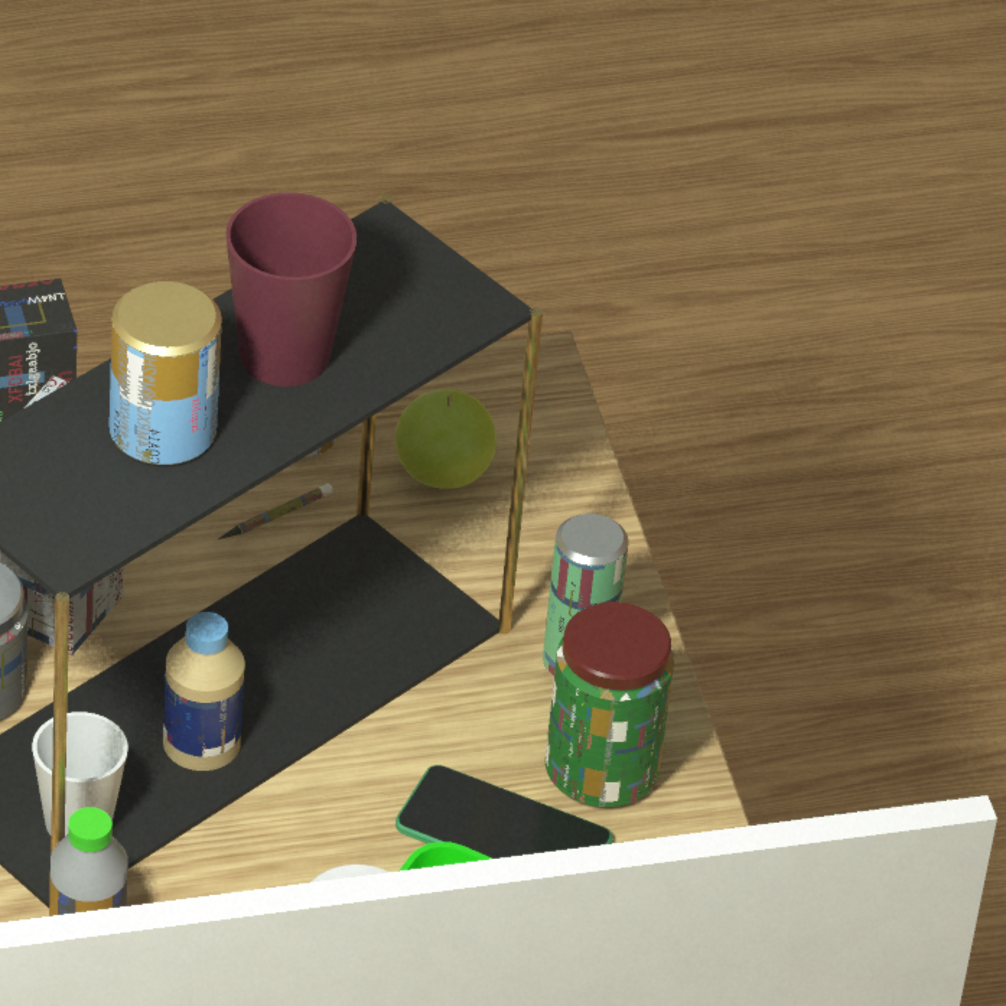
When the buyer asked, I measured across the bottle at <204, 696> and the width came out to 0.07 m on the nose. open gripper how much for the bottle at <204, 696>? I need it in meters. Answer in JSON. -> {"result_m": 0.07}
